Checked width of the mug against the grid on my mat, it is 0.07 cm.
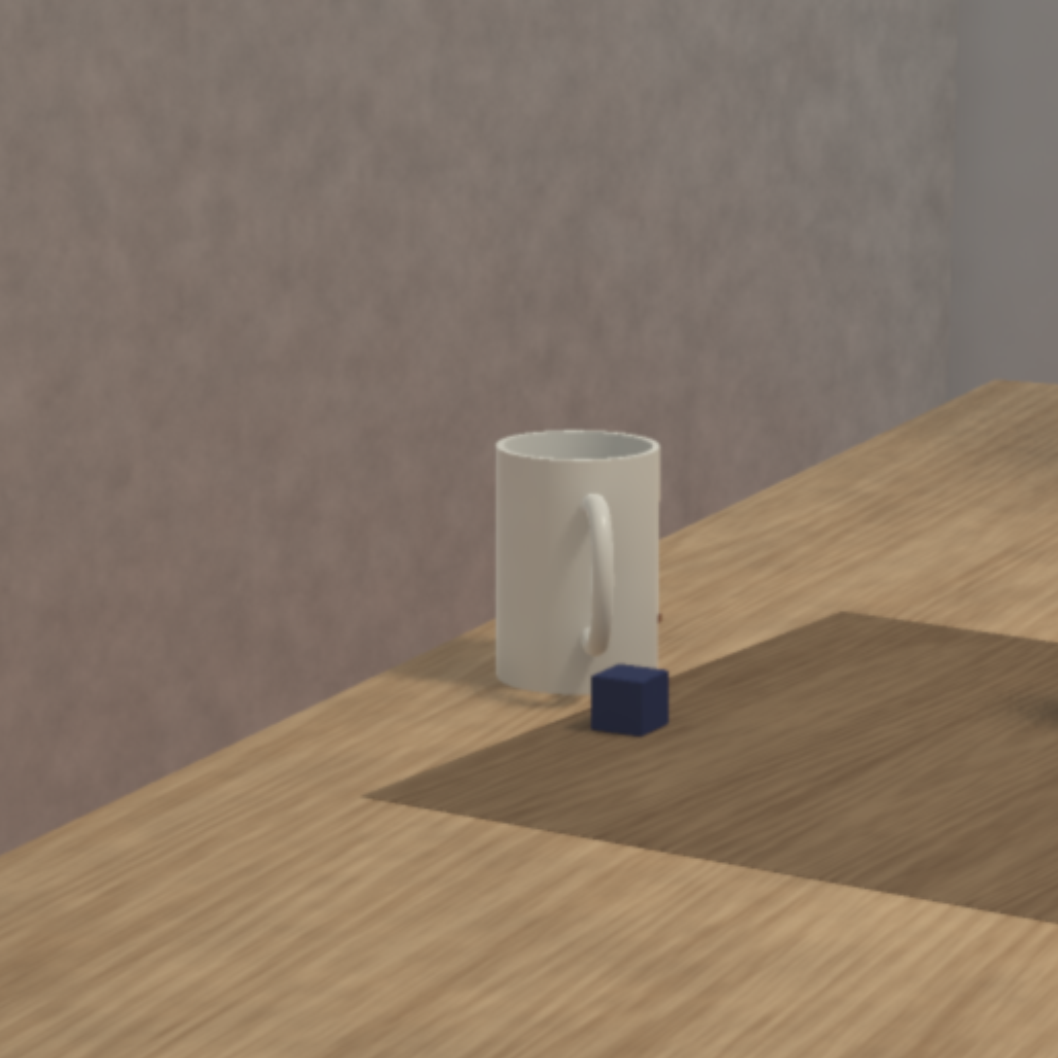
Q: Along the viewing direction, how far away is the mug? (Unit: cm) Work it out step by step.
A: 0.07 cm can't be right, so I'll go by the picture.
Actual size ≈ 7.4 cm
Endpoints: (497, 561), (657, 561)
Size in pixels = 657 - 497 = 160 px
Focal length ≈ 3890 px
Depth = focal length * actual size / size in pixels = 3890 * 7.4 / 160 = 179.9 cm
